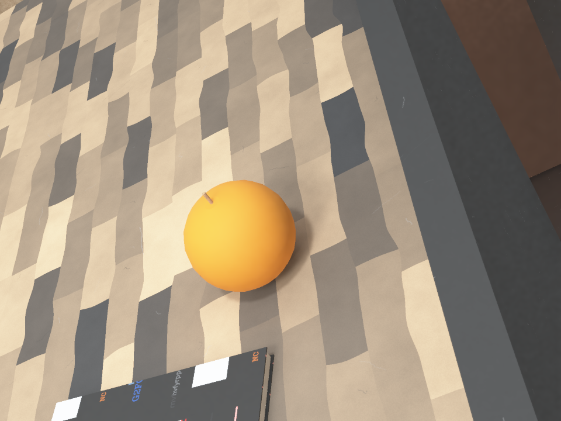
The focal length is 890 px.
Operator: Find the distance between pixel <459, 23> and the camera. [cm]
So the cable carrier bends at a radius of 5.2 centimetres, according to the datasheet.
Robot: 162.5
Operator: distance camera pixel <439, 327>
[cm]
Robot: 52.7
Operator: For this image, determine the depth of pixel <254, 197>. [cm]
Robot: 59.5
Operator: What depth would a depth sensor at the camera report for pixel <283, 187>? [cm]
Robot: 69.3
